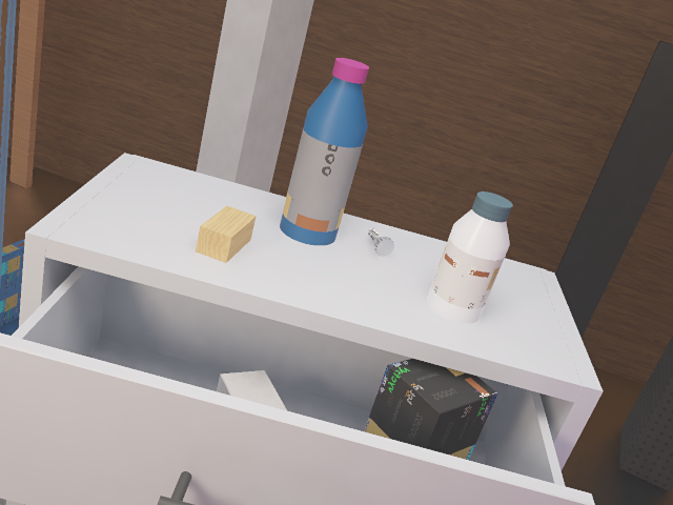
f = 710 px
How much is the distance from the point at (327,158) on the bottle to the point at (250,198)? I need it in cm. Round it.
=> Approx. 13 cm.
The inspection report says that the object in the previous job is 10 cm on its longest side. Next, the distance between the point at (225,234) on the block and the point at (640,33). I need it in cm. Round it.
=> Approx. 283 cm.
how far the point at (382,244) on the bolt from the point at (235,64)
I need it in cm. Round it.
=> Approx. 143 cm.
